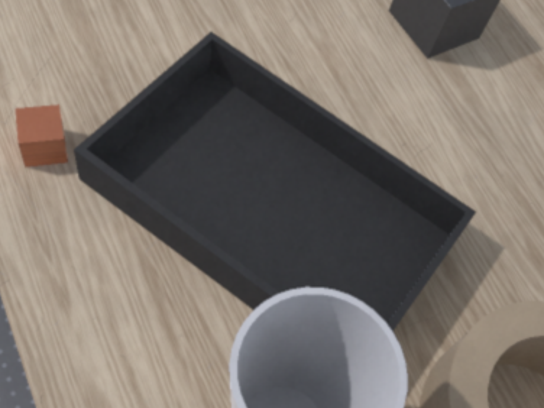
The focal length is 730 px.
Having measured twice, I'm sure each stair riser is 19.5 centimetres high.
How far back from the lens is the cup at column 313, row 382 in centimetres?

37.2

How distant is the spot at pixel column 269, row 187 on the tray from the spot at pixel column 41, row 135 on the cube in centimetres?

13.6

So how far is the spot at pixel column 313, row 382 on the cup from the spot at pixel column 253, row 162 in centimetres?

14.9

